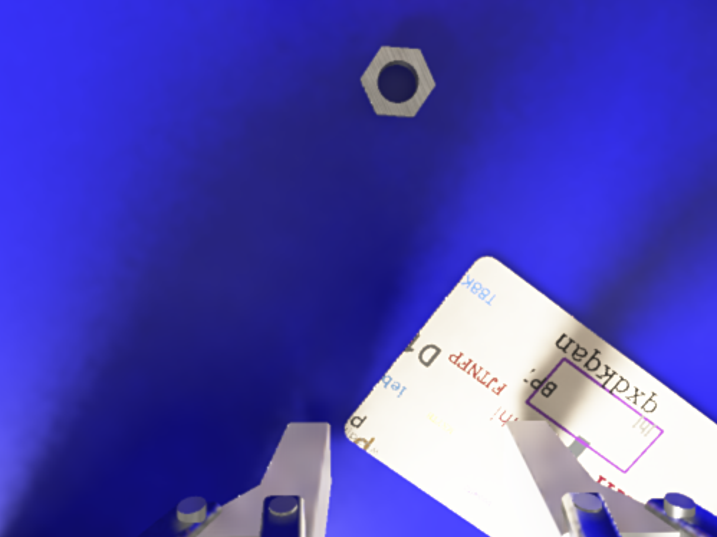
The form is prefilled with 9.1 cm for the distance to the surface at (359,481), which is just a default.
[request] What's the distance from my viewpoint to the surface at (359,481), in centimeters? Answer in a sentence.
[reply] The camera sees the surface at (359,481) at a depth of 13.5cm.
